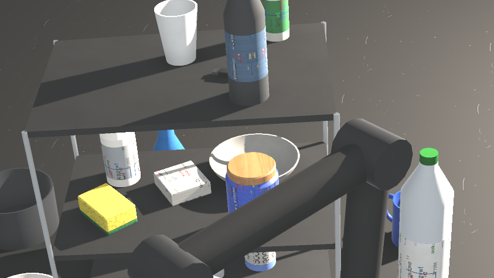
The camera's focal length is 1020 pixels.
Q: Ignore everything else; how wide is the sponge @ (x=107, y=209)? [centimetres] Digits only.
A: 7
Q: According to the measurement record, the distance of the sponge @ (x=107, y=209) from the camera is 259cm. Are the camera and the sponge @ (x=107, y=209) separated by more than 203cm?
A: Yep
